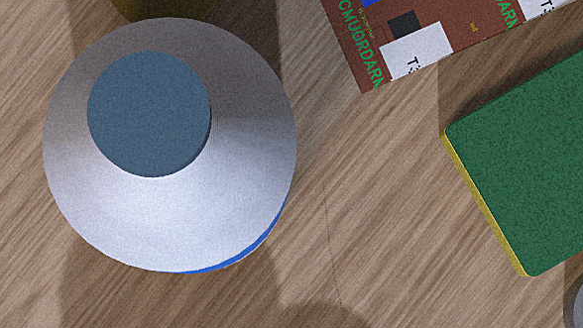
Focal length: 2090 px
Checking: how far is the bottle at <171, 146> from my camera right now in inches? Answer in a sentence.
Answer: Relative to the camera, the bottle at <171, 146> sits at a depth of 19.9 inches.
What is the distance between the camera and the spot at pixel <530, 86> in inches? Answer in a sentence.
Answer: The camera sees the spot at pixel <530, 86> at a depth of 30.6 inches.
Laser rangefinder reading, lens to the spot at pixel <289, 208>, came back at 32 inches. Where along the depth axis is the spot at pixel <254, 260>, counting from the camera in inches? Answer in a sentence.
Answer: The scene depth at the spot at pixel <254, 260> is 31.9 inches.
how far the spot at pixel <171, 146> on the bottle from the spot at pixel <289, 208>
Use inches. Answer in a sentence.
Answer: Between the spot at pixel <171, 146> on the bottle and the spot at pixel <289, 208>, the distance is 12 inches.
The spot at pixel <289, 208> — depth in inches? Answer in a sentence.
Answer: Along the camera's viewing axis, the spot at pixel <289, 208> is 32 inches out.
